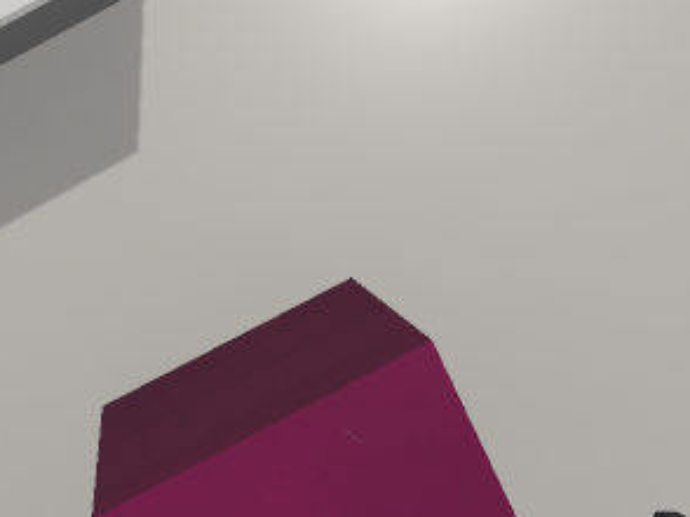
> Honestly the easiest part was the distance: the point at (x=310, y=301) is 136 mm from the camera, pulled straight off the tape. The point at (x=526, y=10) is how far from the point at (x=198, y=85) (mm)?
46
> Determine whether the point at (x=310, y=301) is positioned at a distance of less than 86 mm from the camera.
nope
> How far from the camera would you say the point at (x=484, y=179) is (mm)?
140
